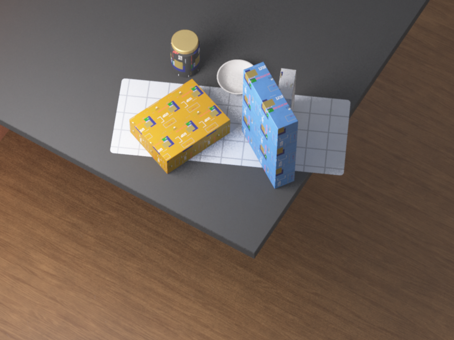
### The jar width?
Just about 0.08 m.

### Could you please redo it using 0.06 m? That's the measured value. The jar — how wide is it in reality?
Using the given value, 0.06 m.

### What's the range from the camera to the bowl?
The depth is 4.21 m.

